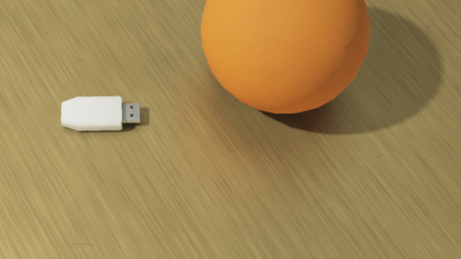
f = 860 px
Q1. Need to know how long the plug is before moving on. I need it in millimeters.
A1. Around 29mm.

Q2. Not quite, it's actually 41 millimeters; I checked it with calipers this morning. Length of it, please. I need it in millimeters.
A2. 41mm.

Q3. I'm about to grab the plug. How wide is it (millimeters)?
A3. Around 18mm.

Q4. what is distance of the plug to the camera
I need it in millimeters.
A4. Around 448mm.

